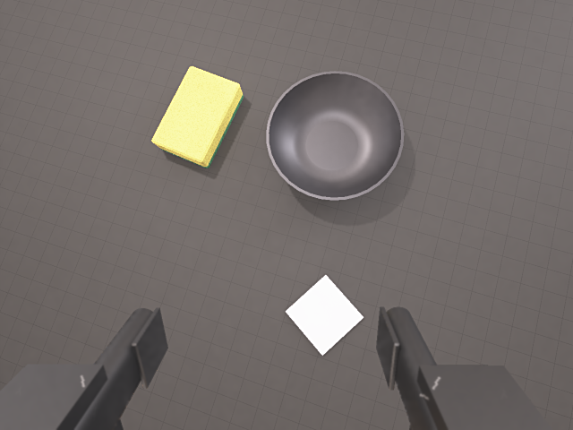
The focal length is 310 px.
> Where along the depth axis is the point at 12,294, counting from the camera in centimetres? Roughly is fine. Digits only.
38
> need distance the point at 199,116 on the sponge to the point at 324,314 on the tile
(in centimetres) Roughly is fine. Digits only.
27
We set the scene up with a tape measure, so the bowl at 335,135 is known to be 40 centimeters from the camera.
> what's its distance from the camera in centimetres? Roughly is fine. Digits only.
40
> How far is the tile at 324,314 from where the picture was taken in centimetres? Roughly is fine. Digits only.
37
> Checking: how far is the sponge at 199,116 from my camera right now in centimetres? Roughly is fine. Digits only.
39
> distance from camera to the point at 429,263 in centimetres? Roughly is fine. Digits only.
37
